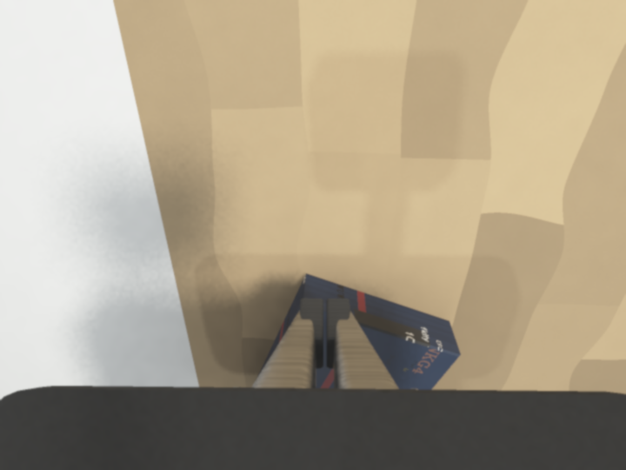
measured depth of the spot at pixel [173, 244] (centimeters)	17.9
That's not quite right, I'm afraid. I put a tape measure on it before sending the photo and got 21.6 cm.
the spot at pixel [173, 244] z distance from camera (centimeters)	21.6
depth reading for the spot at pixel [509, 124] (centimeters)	17.6
